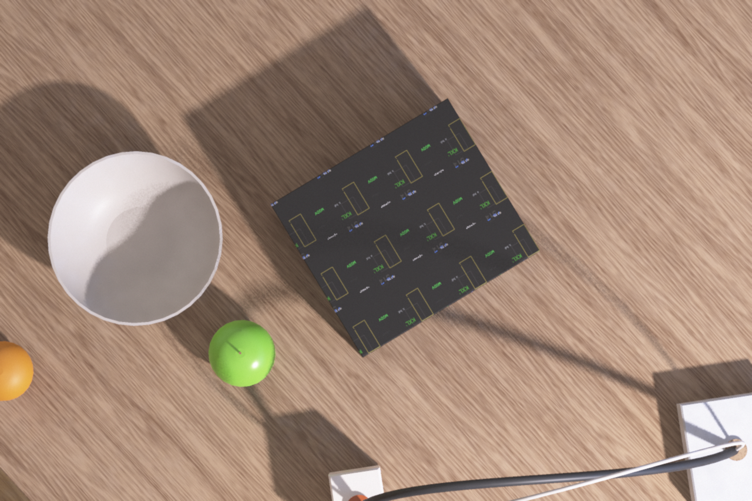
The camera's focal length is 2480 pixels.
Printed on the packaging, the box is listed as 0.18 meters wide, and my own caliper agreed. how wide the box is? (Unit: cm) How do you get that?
Actual span = 18.0 cm (from the question)
Answer: 18.0 cm
